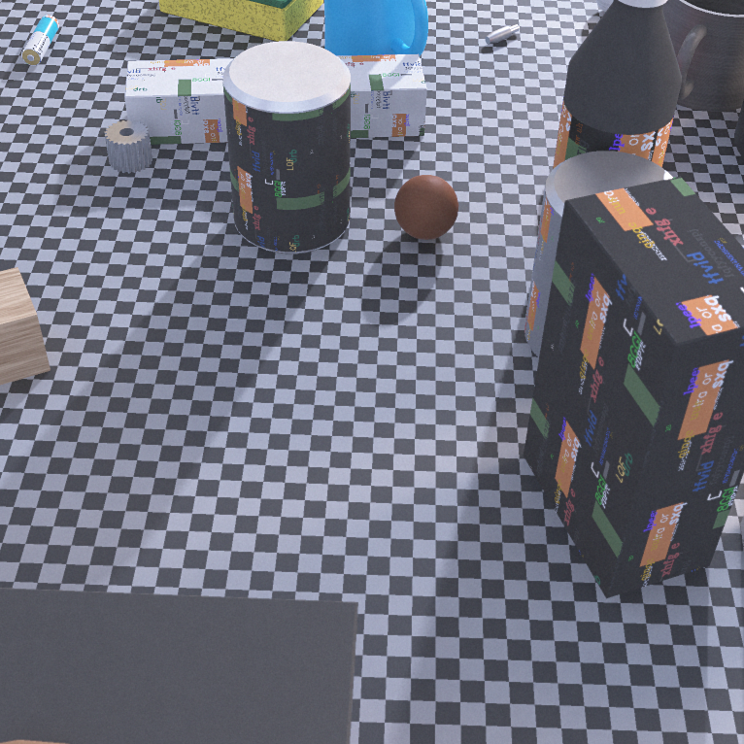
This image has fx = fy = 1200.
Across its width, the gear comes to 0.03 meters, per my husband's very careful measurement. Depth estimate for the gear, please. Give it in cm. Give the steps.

Real size ≈ 3.0 cm (your figure)
Opposite edges: (107, 150), (150, 143)
Size in the image = √((150 − 107)² + (150 − 143)²) = 44 px
Depth = focal length × real size ÷ size in the image = 1200 × 3.0 ÷ 44 = 81.8 cm
